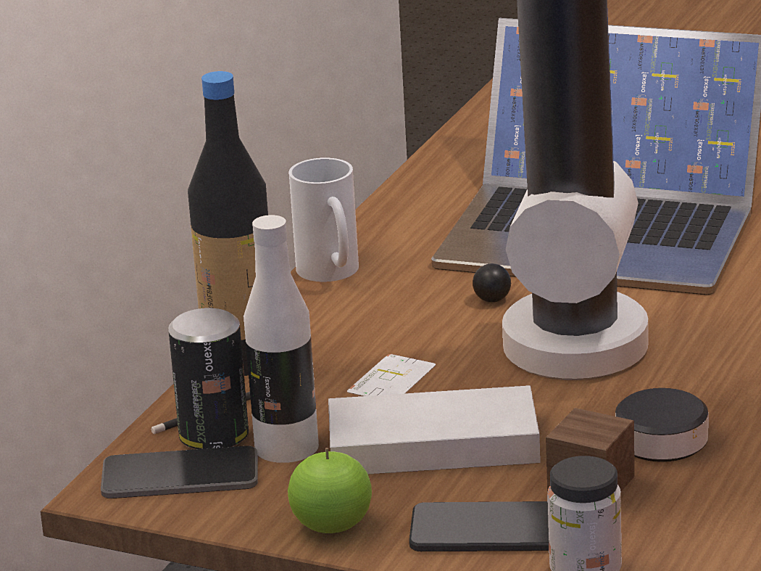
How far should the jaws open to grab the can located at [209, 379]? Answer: ~0.06 meters.
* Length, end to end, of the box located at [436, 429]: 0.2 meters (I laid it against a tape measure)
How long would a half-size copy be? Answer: 0.1 meters.
